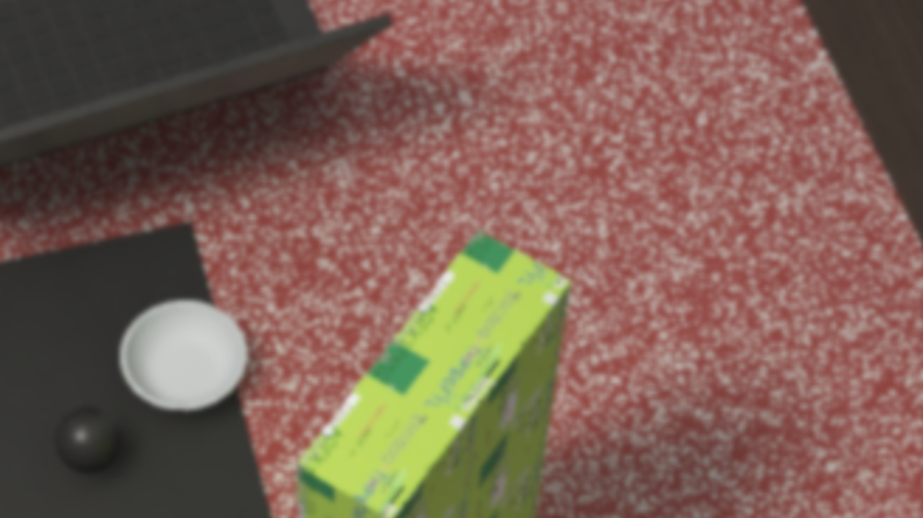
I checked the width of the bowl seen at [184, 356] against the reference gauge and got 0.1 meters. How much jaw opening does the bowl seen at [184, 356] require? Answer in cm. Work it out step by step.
Actual size ≈ 10.0 cm (as stated)
No estimate is needed, so the answer is 10.0 cm.
